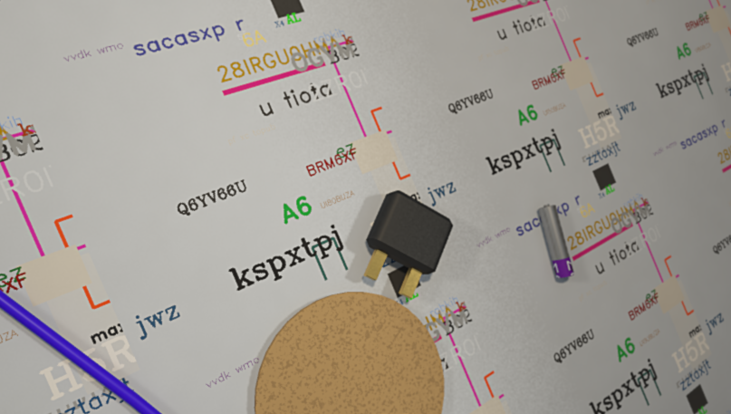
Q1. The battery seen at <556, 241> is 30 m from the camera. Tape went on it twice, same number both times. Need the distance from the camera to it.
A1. It looks closer to 30.4 cm, so I'd double-check that 30 m.

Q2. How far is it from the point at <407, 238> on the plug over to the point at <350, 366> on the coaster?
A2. 7.1 cm.

